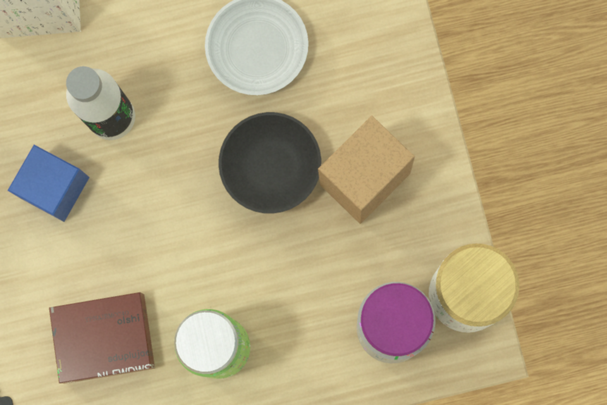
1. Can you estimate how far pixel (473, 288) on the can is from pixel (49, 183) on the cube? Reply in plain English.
Looks like 414 mm.
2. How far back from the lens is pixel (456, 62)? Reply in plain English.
Close to 2085 mm.
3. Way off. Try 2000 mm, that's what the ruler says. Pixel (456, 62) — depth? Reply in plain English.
I'll go with the given 2000 mm.
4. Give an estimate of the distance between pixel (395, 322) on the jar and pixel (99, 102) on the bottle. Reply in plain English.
It comes to 320 mm.
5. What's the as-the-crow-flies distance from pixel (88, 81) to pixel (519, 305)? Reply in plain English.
1015 mm
